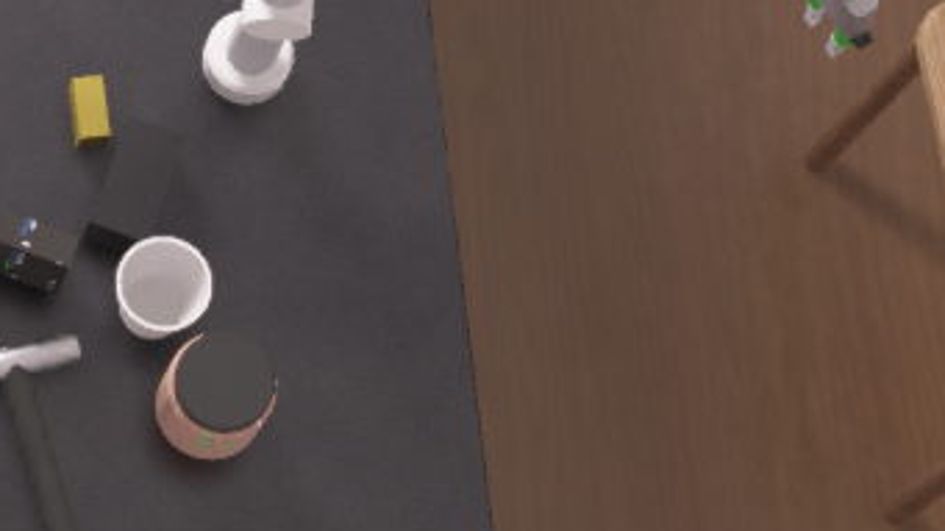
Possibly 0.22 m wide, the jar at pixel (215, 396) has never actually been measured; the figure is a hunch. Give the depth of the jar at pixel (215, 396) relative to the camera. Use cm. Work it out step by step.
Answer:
Physical span ≈ 8.7 cm
Opposite edges: (170, 364), (260, 424)
Apparent span = √((260 - 170)² + (424 - 364)²) = 108 px
Focal length ≈ 4760 px
Distance = focal length × physical span / apparent span = 4760 × 8.7 / 108 = 383.4 cm
